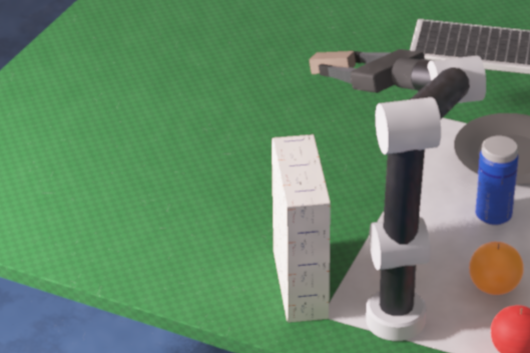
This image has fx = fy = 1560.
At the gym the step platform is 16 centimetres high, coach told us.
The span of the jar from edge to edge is 6 centimetres.
